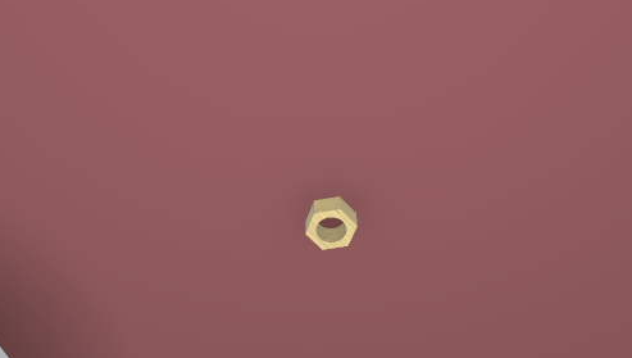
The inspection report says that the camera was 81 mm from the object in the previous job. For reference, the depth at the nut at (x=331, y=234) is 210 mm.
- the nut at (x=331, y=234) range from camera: 210 mm
